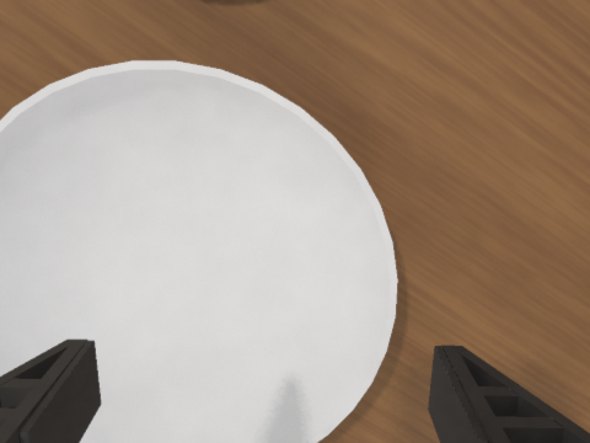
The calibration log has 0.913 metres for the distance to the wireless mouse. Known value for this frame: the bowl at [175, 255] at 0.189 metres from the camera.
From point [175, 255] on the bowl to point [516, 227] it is 0.121 metres.
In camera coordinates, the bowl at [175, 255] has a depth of 0.189 metres.
